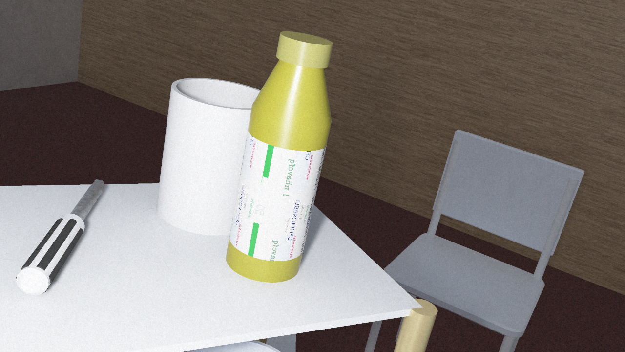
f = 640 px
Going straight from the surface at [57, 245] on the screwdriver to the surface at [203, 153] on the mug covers 10 cm.
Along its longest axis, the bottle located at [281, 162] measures 15 cm.
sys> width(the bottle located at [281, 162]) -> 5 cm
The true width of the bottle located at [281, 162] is 5 cm.
